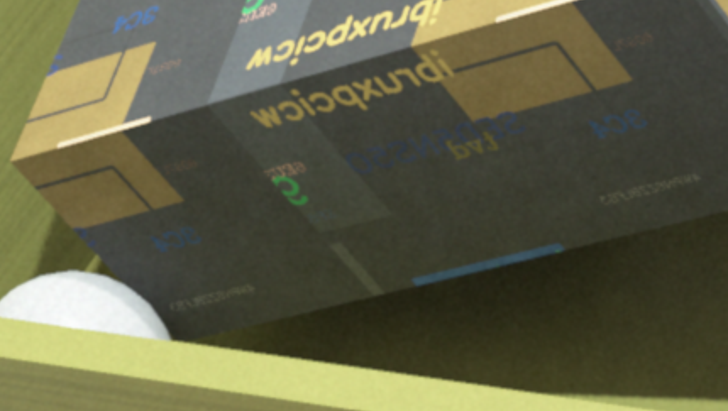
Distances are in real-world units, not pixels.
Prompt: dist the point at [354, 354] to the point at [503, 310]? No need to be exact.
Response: 4 cm

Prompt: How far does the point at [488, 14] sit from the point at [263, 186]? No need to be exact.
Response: 9 cm

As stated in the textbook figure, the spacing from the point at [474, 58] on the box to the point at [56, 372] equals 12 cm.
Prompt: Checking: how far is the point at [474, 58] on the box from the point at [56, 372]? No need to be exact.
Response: 12 cm

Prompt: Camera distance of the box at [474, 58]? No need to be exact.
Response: 85 cm

